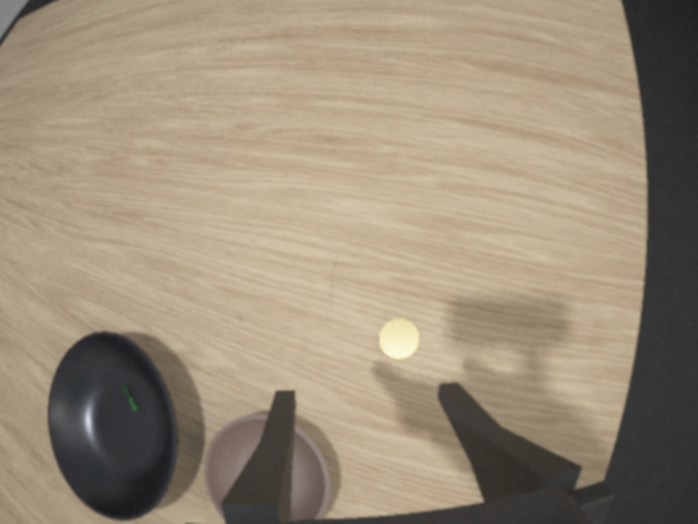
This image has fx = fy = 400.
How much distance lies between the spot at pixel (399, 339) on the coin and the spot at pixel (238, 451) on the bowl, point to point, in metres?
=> 0.13 metres.
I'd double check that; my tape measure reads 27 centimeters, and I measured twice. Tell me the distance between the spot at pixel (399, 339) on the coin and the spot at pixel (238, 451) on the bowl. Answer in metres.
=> 0.27 metres.
